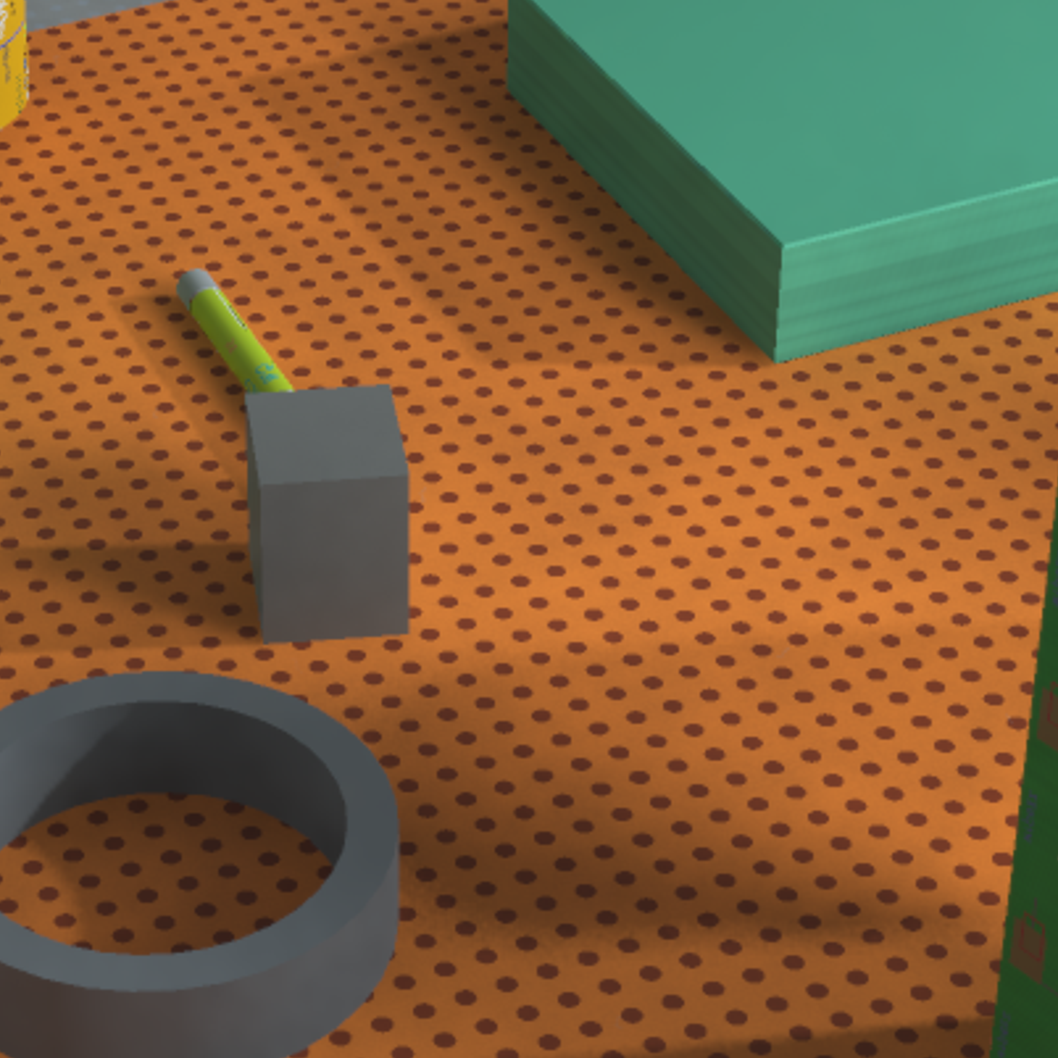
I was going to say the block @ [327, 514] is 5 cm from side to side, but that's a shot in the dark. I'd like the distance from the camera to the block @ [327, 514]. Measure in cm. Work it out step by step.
Real size ≈ 3.4 cm
Endpoints: (247, 519), (407, 508)
Apparent size = √((407 - 247)² + (519 - 508)²) = 160 px
Focal length ≈ 3830 px
Depth = focal length · real size / apparent size = 3830 · 3.4 / 160 = 81.4 cm
